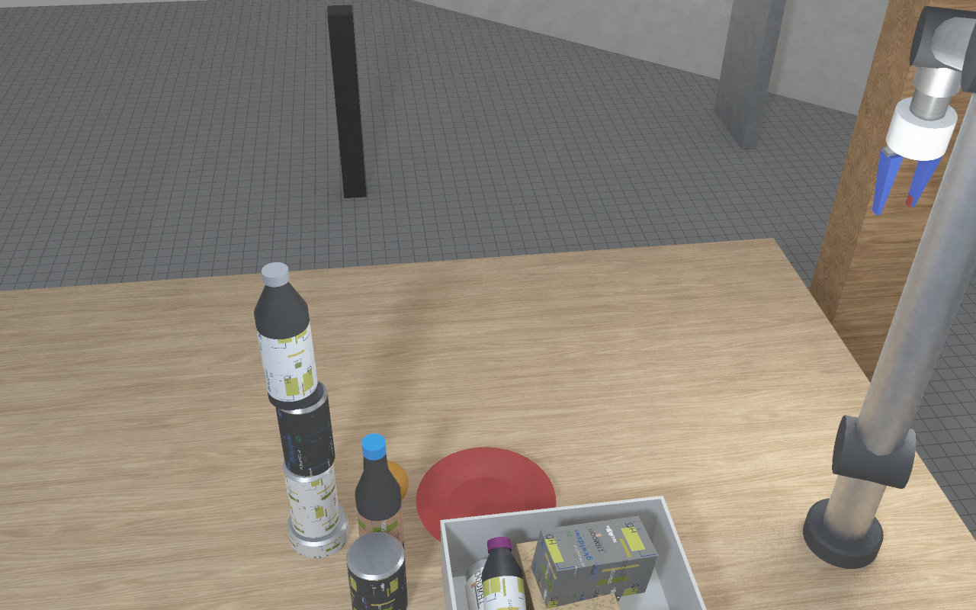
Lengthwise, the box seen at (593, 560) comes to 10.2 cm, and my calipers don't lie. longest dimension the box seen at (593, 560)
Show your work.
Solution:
True size ~ 10.2 cm (as stated)
No estimate is needed, so the answer is 10.2 cm.
